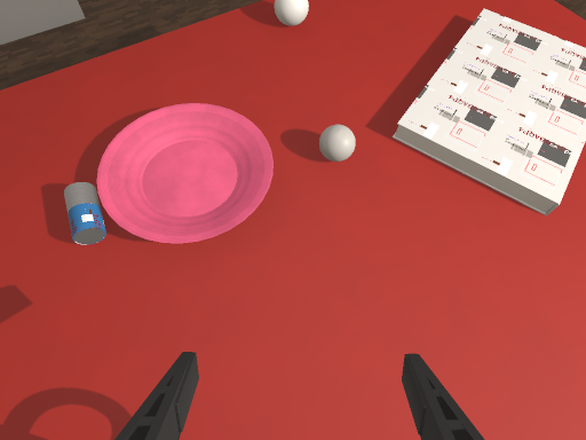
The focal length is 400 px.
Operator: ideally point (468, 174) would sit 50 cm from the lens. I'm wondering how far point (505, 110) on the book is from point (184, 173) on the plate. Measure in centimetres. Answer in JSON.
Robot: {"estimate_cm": 33.6}
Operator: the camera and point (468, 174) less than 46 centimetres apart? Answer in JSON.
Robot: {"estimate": true}
